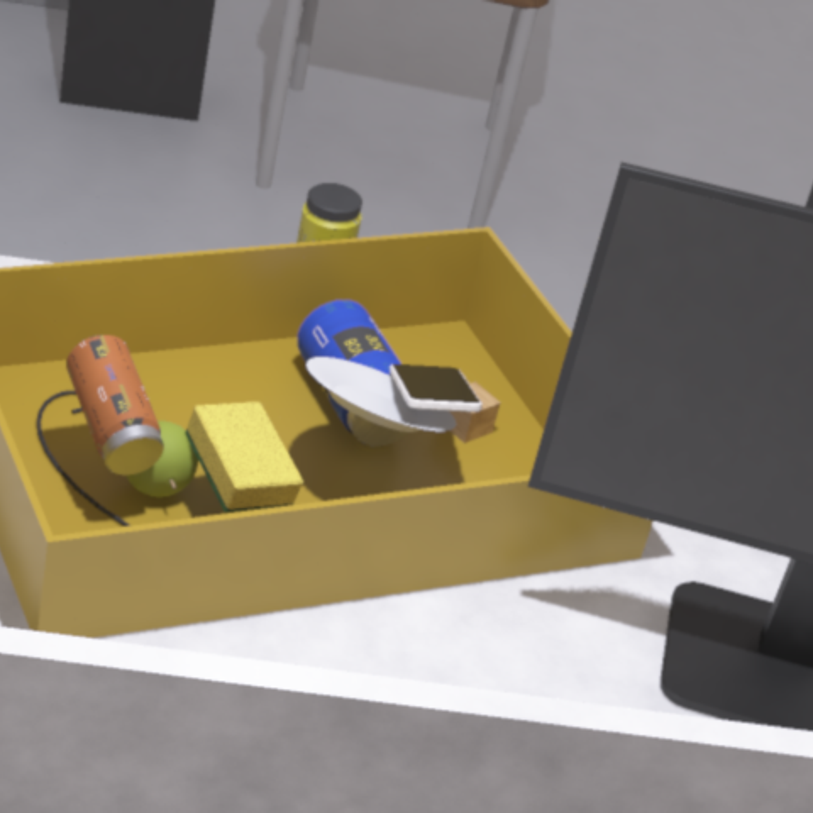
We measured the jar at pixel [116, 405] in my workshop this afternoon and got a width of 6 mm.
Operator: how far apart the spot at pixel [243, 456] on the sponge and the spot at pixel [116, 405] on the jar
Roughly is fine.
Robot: 12 cm.
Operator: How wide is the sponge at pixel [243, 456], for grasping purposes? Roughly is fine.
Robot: 8 cm.
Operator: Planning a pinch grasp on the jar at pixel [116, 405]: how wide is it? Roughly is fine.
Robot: About 6 cm, going by the photo. Is 6 mm a typo?
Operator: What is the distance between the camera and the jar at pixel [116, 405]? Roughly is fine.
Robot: 186 cm.
